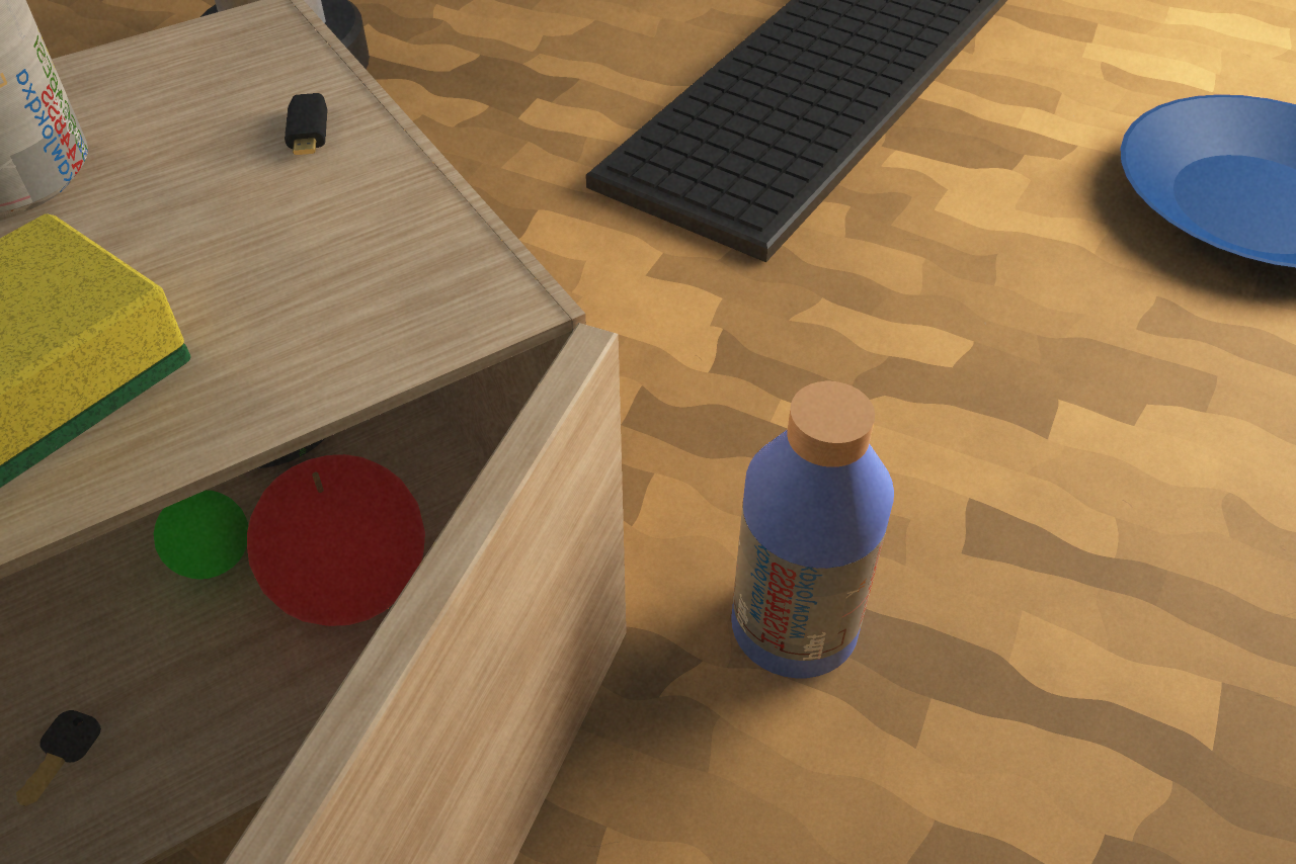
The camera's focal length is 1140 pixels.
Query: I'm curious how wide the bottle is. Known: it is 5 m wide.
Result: It looks closer to 5 centimeters, so I'd double-check that 5 m.
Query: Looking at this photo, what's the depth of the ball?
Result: Roughly 49 centimeters.
